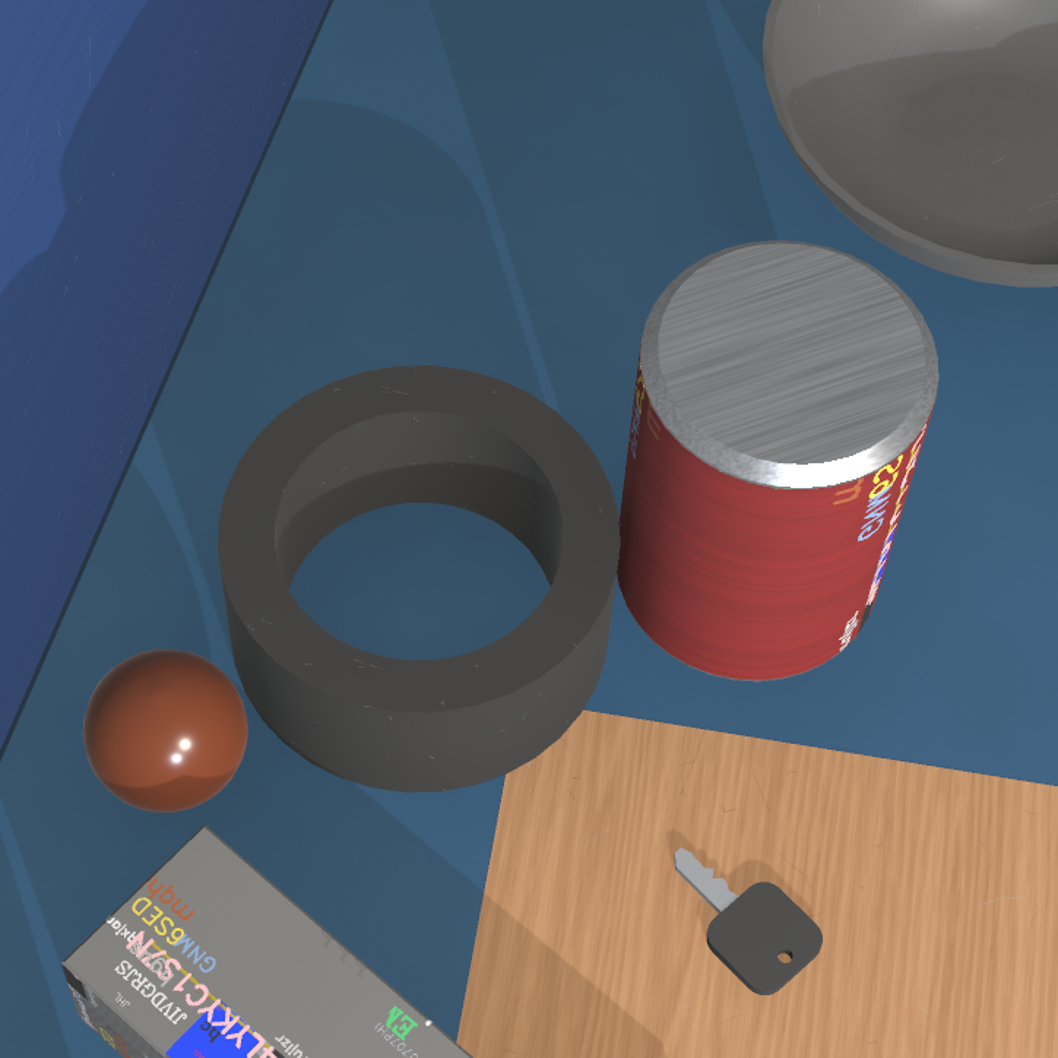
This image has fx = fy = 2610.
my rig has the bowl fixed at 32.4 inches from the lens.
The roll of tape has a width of 4 inches.
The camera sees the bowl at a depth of 32.4 inches.
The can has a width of 2.8 inches.
